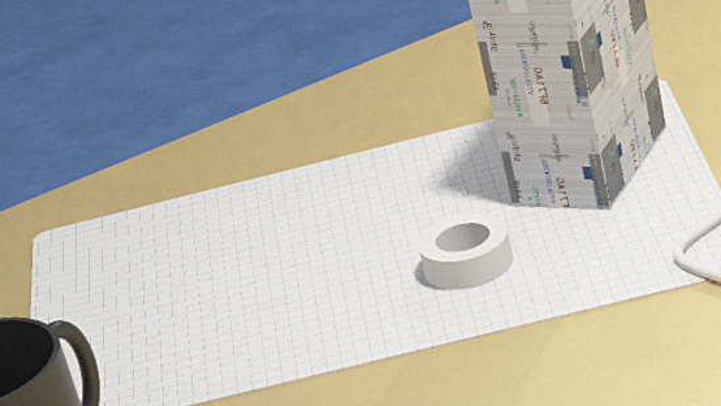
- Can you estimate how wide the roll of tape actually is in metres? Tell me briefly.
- The span of the roll of tape from edge to edge is 0.05 metres.
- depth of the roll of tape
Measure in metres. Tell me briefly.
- The camera sees the roll of tape at a depth of 1.36 metres.
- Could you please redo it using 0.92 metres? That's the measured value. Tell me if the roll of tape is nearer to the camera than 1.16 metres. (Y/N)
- Y
